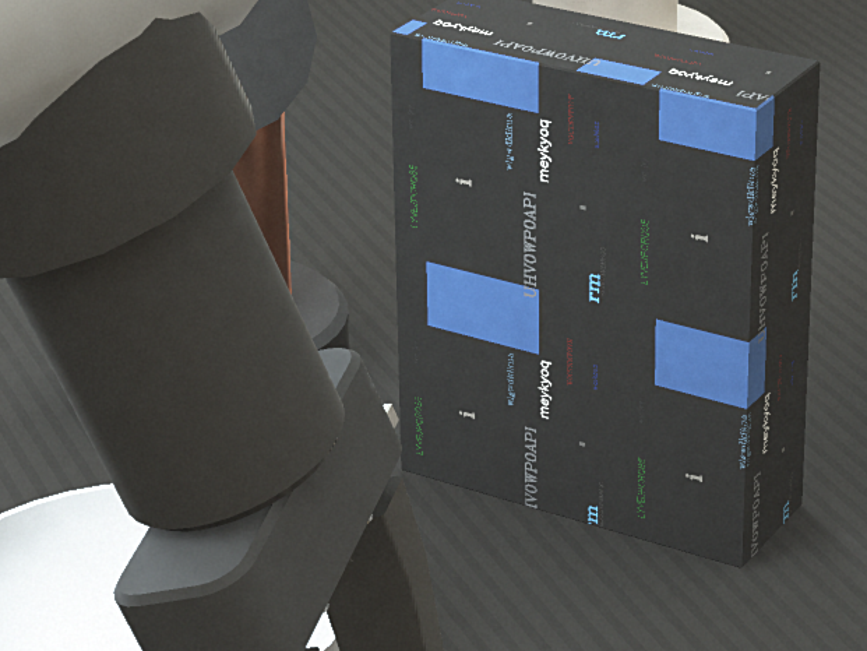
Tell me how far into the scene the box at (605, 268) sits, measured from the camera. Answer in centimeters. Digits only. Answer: 112.2
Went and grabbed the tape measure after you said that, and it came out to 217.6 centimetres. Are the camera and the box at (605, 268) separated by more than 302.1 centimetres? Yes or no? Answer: no
